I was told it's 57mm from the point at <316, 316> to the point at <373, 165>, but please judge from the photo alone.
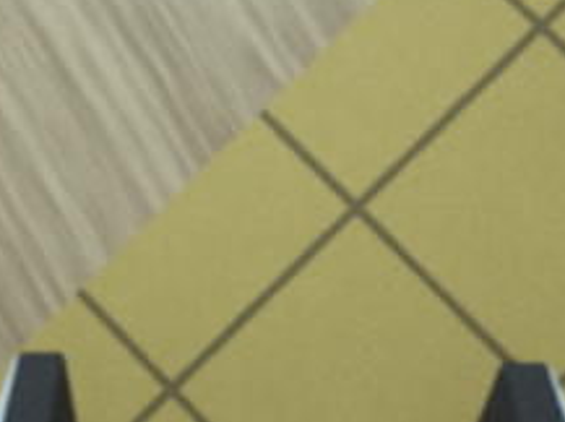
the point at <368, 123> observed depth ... 151mm
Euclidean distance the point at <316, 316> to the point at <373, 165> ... 30mm
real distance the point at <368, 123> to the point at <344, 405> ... 52mm
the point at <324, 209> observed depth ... 151mm
